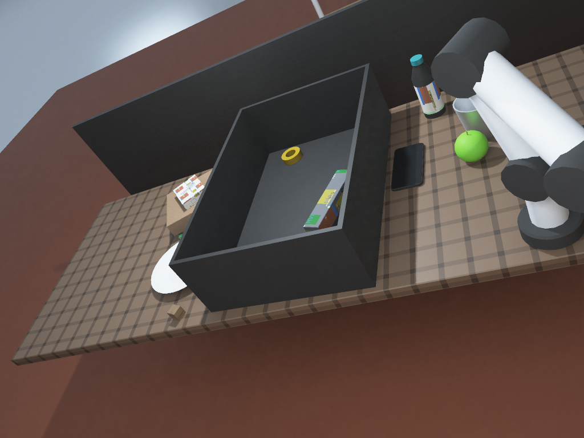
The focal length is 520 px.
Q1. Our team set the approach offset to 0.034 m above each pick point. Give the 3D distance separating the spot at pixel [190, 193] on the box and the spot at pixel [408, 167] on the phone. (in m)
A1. 0.619

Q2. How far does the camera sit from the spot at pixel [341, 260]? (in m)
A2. 0.987

